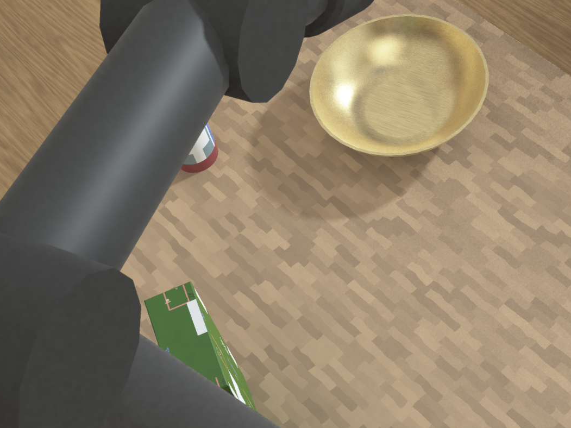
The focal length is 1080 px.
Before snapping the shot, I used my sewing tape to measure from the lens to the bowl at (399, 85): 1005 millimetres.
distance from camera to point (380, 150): 956 millimetres.
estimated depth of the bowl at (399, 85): 1005 millimetres.
